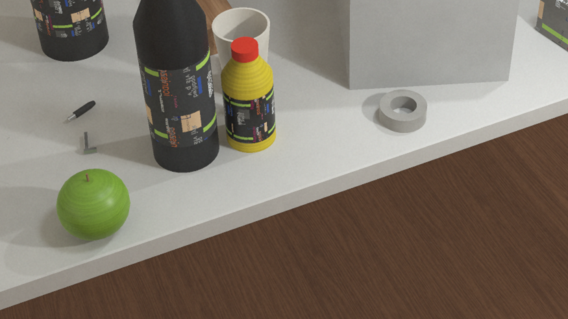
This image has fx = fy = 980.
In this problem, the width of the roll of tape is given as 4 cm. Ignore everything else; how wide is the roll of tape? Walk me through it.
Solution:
True span ~ 4.0 cm (as stated)
Answer: 4.0 cm
